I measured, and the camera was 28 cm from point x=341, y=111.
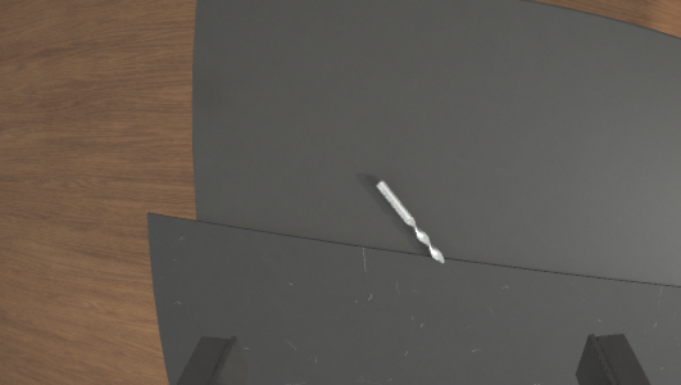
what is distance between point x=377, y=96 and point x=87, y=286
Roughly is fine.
134 cm
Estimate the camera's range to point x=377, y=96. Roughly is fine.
27 cm
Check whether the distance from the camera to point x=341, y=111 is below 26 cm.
No
